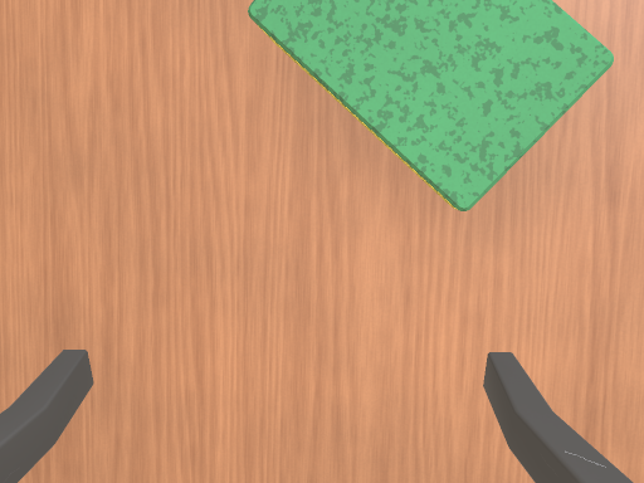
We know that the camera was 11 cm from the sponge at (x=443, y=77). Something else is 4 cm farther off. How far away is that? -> That comes to 15 cm.
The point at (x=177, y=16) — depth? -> The camera is 14.2 cm from the point at (x=177, y=16).
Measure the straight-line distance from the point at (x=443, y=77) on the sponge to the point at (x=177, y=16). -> Straight line: 7.5 cm.
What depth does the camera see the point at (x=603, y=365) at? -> The camera is 13.1 cm from the point at (x=603, y=365).
